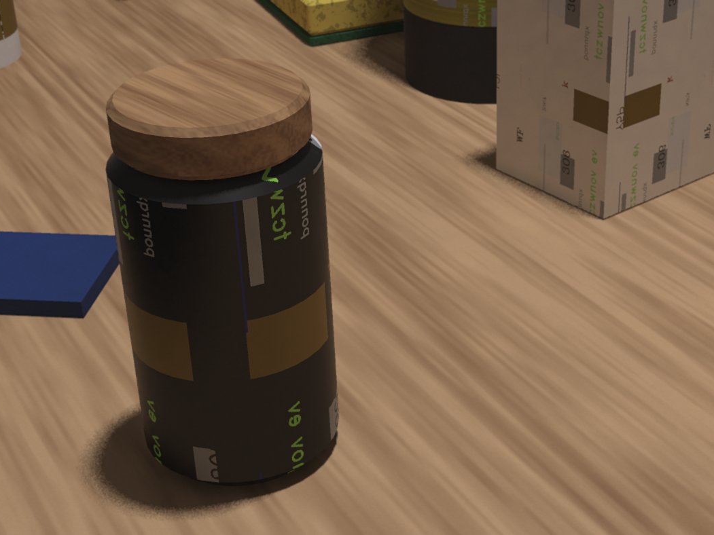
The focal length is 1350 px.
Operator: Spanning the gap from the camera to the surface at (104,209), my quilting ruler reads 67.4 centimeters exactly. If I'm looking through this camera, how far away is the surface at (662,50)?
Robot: It's 62 centimeters away.
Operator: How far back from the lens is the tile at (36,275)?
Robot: The camera is 59.9 centimeters from the tile at (36,275).
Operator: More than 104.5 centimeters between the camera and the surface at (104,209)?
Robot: Nope
